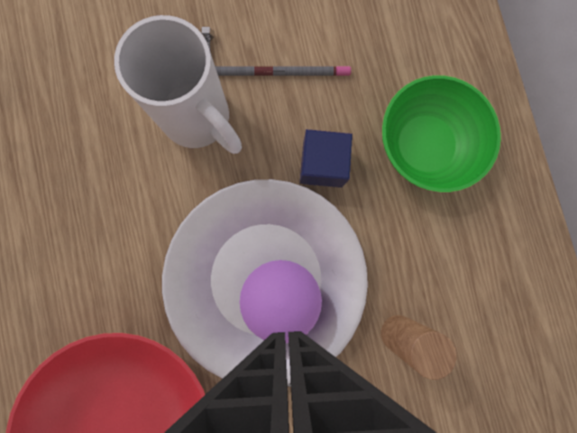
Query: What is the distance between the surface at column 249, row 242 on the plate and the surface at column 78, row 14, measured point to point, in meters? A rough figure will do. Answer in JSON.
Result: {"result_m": 0.28}
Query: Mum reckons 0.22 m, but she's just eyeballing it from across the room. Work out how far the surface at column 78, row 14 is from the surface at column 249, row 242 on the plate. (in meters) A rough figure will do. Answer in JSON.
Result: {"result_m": 0.28}
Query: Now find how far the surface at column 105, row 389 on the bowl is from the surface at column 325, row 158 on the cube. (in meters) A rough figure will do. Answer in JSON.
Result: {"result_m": 0.28}
